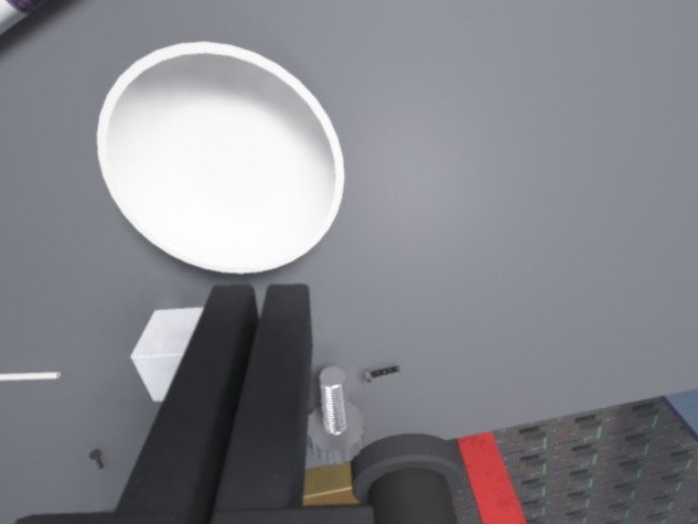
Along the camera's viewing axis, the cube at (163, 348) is 19.3 centimetres out.
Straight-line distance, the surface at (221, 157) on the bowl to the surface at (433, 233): 10.8 centimetres.
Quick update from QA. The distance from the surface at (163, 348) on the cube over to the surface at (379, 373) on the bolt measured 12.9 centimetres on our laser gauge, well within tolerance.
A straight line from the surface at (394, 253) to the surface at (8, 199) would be 18.2 centimetres long.
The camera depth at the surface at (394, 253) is 20.5 centimetres.
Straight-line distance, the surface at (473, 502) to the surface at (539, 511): 43.9 centimetres.
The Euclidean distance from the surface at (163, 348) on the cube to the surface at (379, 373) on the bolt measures 12.9 centimetres.
